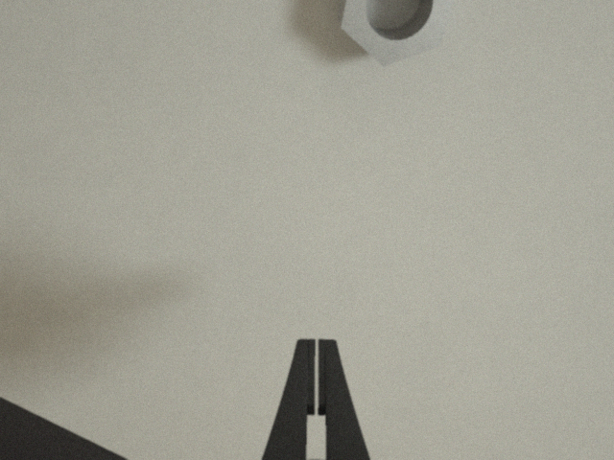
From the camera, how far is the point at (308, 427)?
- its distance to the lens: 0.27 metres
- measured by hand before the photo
0.27 metres
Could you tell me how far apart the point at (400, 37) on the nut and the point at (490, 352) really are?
~0.164 metres
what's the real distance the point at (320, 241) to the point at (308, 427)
~0.127 metres
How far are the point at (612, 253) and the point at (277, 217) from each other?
~0.144 metres
